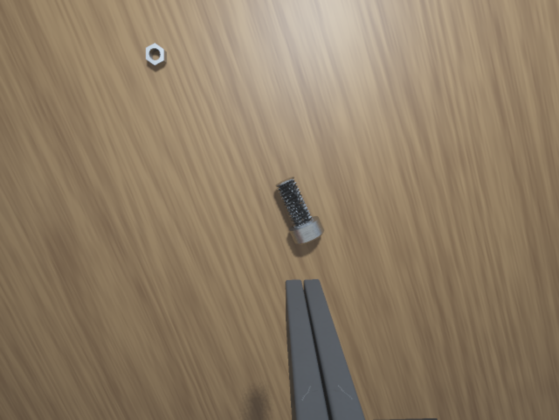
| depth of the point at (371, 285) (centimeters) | 33.2 |
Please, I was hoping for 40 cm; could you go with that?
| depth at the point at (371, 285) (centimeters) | 33.2 |
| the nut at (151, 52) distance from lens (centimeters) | 29 |
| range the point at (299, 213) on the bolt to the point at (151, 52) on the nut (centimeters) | 19.9 |
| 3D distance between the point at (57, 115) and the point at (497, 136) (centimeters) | 42.1 |
